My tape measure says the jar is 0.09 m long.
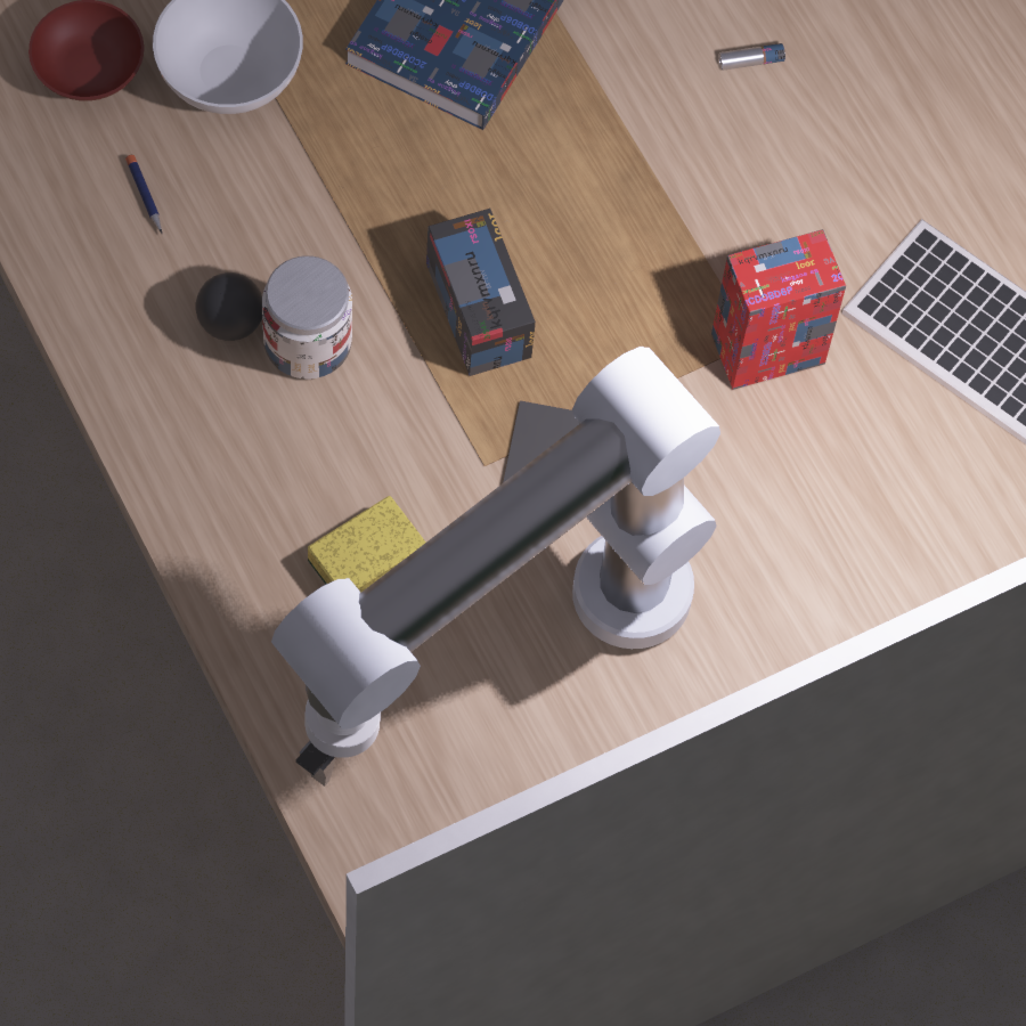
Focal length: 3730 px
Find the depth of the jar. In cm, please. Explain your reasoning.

True size = 9.0 cm (as stated)
Edge pixels: (307, 255), (307, 377)
Size in pixels = 377 - 255 = 122 px
Distance = focal length * true size / size in pixels = 3730 * 9.0 / 122 = 275.2 cm
